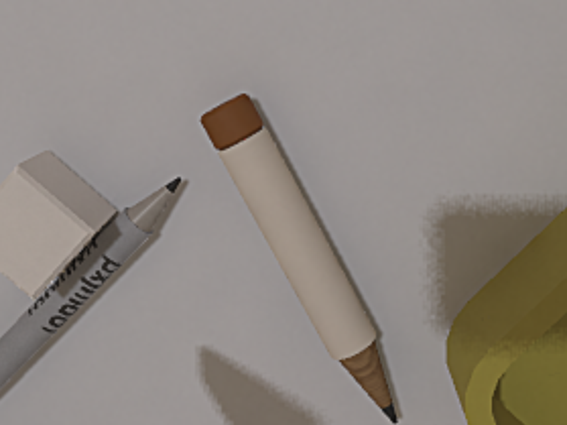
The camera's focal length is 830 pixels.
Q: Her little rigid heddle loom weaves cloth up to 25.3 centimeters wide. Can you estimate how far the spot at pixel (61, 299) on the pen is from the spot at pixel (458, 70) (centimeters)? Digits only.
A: 12.4
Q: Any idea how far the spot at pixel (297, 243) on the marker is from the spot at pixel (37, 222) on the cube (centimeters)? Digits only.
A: 6.6
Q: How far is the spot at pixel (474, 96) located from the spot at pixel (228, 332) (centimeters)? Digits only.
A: 9.6
